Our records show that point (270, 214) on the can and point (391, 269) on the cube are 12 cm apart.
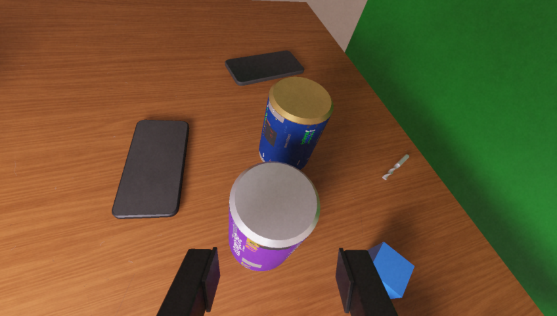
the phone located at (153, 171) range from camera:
22.3 cm.
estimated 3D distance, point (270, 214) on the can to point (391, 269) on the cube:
12 cm.
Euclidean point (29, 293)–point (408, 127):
58.5 cm.
